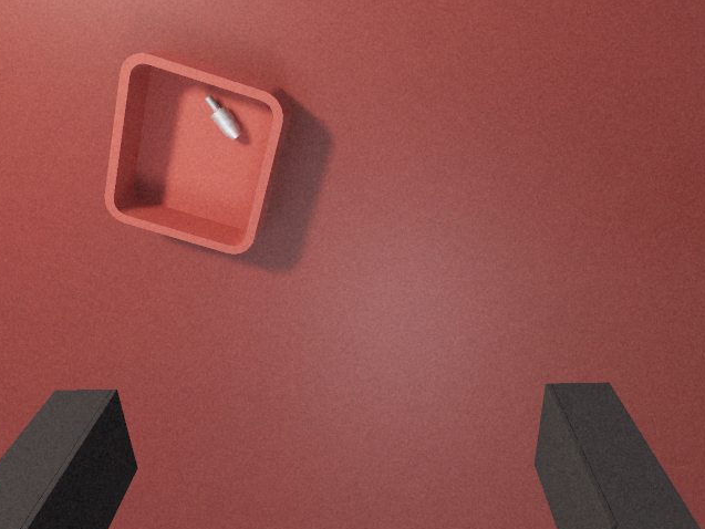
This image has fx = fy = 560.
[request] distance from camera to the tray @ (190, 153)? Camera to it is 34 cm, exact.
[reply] 34 cm.
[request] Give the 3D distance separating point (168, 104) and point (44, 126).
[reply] 8 cm.
